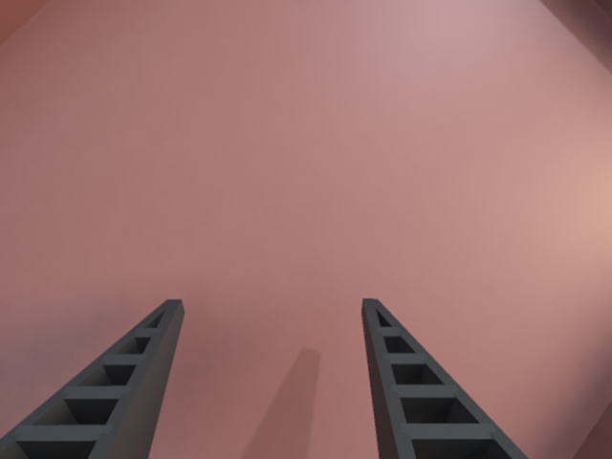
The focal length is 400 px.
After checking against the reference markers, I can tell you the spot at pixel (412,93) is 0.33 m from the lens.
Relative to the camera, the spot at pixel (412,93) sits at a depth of 0.33 m.
